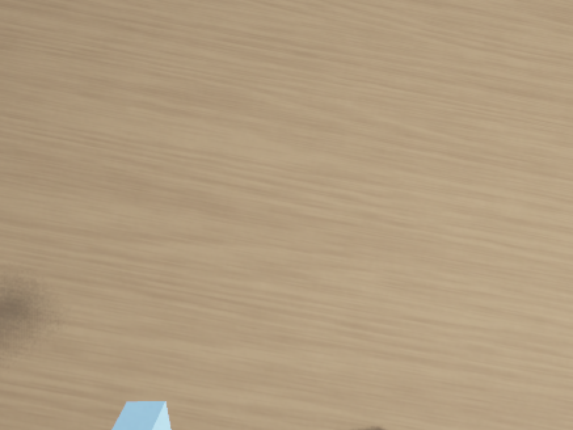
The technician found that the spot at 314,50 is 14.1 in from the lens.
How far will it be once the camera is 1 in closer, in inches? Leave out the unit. 13.1
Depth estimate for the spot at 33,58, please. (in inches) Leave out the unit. 13.6
